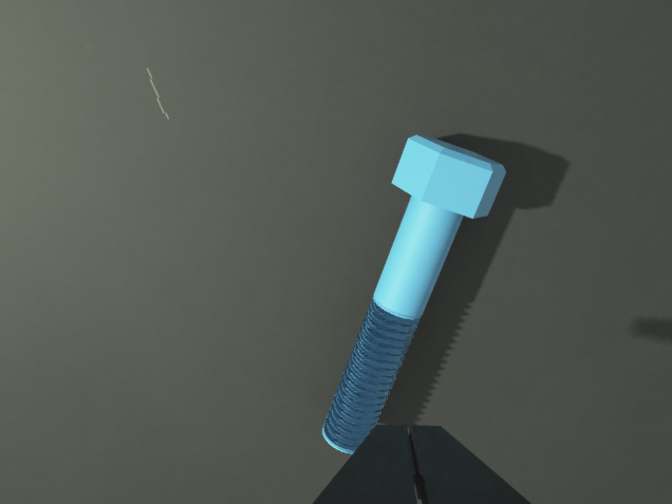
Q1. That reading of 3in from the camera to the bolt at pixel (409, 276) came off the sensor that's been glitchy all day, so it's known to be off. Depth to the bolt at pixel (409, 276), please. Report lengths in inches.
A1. 6.3in

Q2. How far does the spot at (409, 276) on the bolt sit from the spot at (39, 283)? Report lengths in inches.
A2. 4.7in

